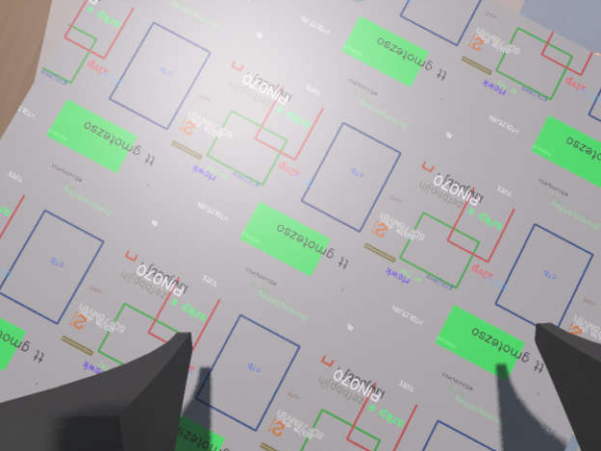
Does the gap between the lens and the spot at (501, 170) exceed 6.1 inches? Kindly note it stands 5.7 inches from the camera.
No.
